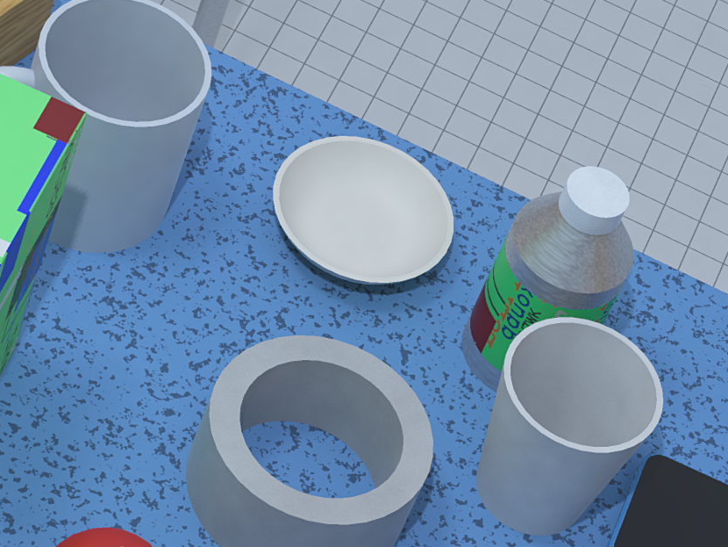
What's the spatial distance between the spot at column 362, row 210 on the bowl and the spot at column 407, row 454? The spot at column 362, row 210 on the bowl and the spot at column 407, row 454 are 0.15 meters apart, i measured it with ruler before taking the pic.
0.15 meters
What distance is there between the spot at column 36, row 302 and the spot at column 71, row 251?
0.03 meters
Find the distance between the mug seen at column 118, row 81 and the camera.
1.42 meters
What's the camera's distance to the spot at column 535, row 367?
1.37 meters
